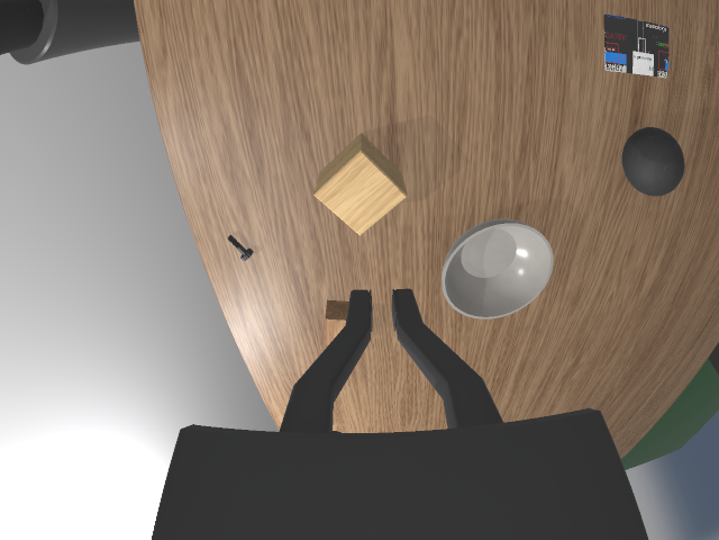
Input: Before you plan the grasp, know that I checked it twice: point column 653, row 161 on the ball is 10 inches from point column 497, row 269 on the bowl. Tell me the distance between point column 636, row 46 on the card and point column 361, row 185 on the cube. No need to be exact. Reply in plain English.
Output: The 3D distance between point column 636, row 46 on the card and point column 361, row 185 on the cube comes to 15 inches.
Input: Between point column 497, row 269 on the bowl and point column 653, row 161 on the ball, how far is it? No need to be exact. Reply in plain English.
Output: The vector from point column 653, row 161 on the ball to point column 497, row 269 on the bowl has a length of 10 inches.
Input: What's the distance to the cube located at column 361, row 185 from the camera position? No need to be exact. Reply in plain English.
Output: The cube located at column 361, row 185 has a depth from the camera of 13 inches.
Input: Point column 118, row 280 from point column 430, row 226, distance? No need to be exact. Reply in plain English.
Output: Between point column 118, row 280 and point column 430, row 226, the distance is 32 inches.
